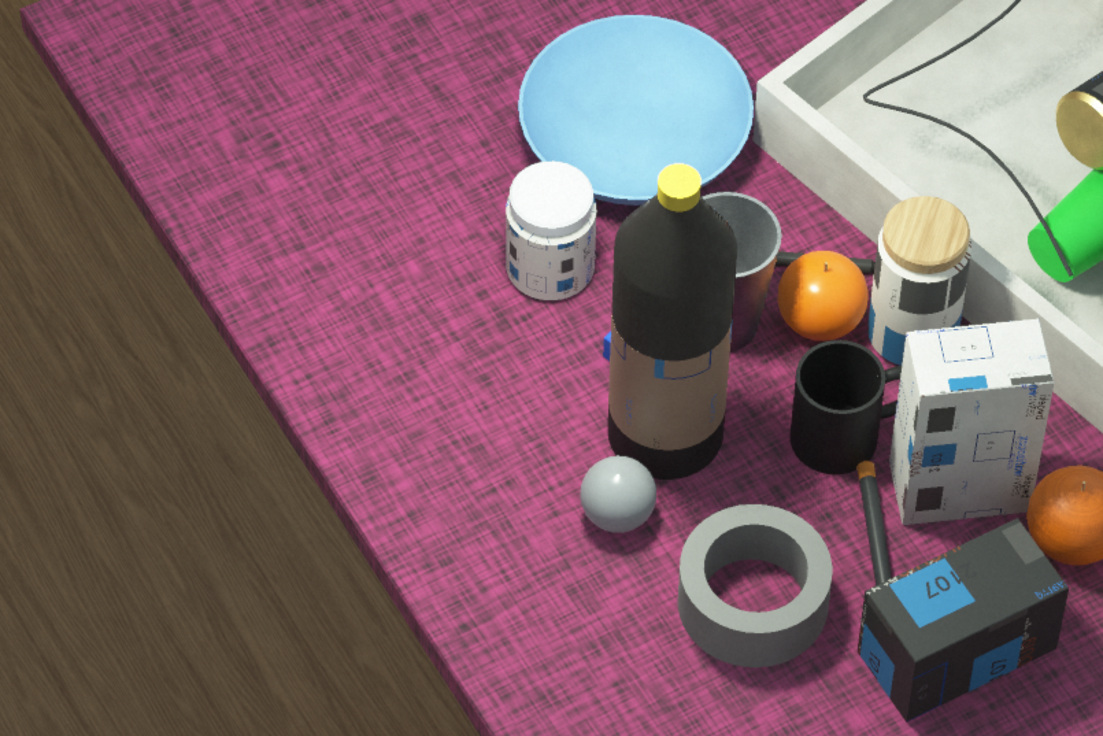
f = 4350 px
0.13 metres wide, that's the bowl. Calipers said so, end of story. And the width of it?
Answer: 0.13 metres
